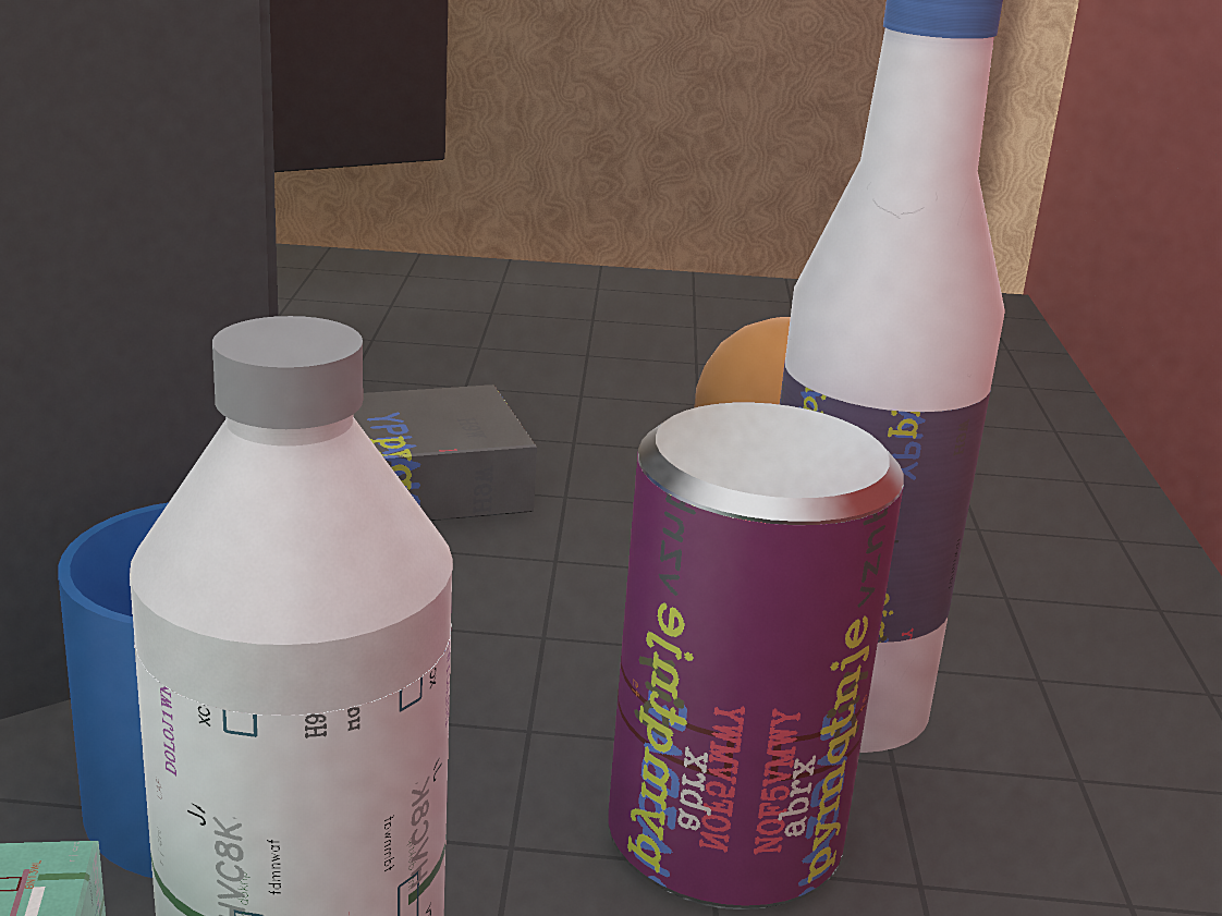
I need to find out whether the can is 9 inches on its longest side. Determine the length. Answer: Roughly 5.2 inches
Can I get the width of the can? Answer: Roughly 2.5 inches
